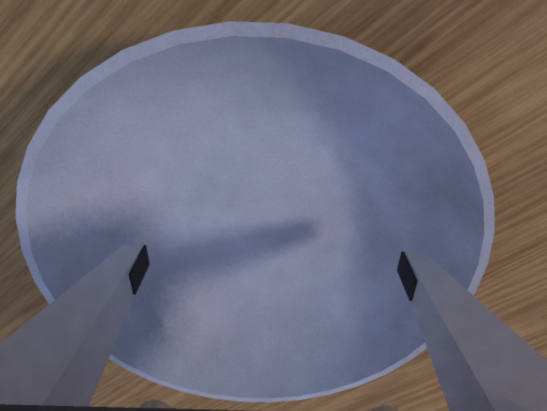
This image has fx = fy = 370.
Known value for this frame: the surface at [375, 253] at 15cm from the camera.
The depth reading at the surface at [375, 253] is 15cm.
